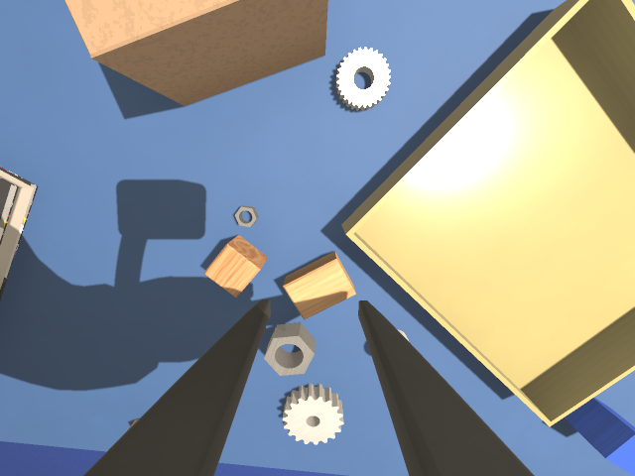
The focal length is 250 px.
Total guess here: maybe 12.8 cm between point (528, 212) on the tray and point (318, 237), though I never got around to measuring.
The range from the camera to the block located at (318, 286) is 16.8 cm.
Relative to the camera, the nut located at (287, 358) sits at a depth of 19.6 cm.
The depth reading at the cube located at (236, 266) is 15.8 cm.
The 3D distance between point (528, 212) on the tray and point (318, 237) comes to 14.3 cm.
